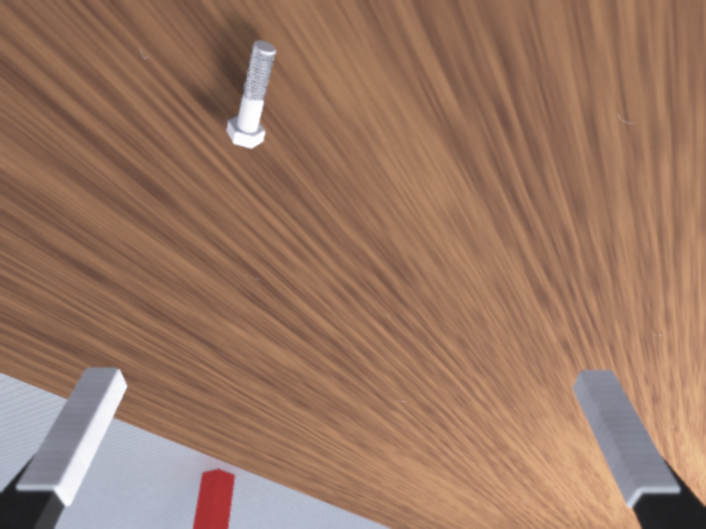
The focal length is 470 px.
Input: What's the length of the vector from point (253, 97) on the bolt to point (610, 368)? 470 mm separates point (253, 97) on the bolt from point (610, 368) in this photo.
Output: 470 mm.
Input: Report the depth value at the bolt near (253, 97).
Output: 243 mm.
